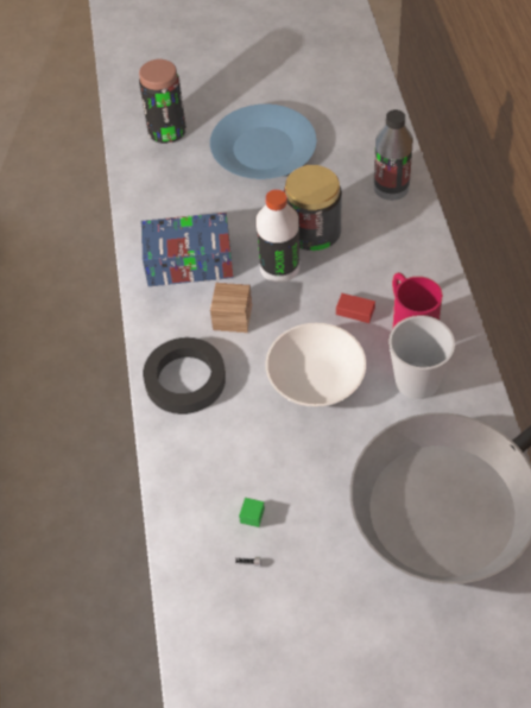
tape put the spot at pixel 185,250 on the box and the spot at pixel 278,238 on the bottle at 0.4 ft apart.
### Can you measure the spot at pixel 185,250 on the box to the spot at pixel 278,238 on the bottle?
0.4 ft.

